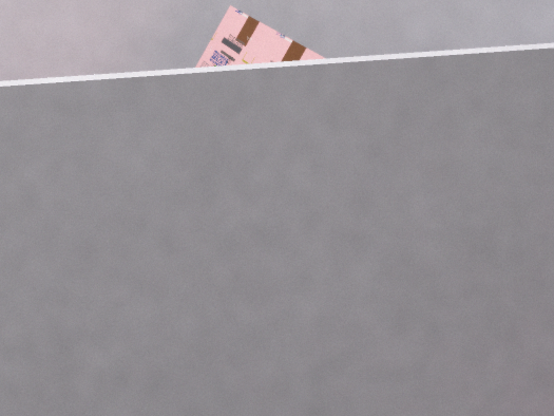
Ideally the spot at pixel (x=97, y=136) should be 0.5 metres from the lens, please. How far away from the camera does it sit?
0.565 metres.
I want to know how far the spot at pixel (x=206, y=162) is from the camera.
0.576 metres.
